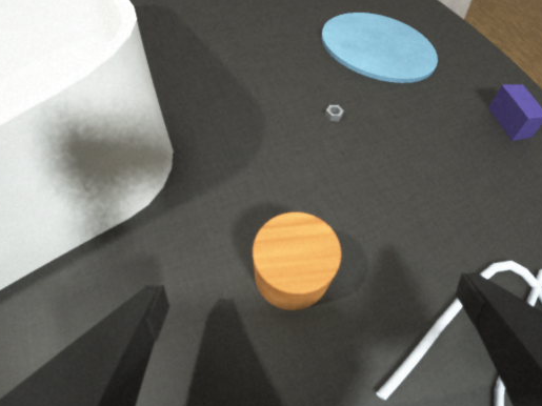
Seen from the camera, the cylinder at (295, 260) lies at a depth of 131 mm.
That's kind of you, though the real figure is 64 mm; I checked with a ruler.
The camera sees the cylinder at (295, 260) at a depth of 64 mm.
